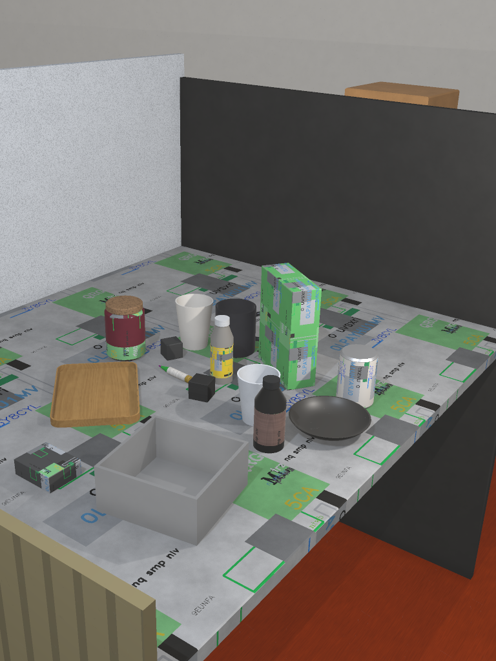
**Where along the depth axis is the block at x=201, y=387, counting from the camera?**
1.51 metres

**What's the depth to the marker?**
1.6 metres

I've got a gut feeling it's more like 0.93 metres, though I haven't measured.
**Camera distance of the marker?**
1.6 metres

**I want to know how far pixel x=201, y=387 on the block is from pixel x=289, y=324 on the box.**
0.21 metres

